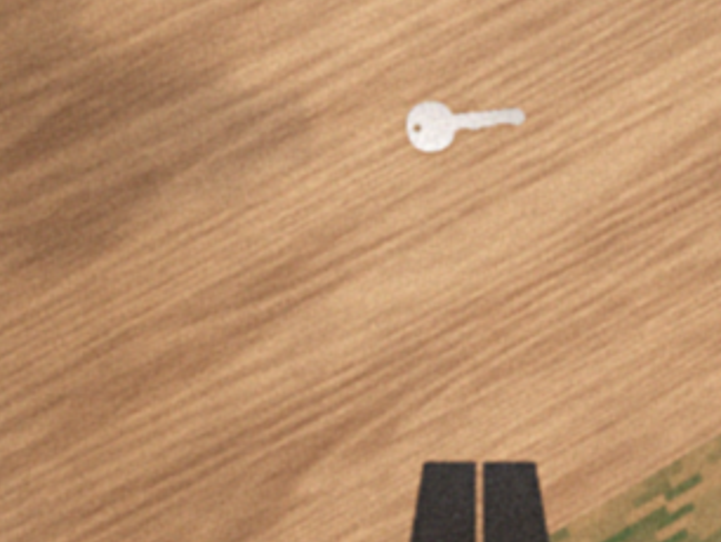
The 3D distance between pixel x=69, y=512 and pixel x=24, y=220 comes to 13.3 centimetres.
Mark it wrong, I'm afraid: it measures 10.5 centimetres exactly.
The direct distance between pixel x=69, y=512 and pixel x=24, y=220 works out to 10.5 centimetres.
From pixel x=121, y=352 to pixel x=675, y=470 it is 104.1 centimetres.
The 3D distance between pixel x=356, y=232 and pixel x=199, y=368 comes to 7.3 centimetres.
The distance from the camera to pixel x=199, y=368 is 24.8 centimetres.
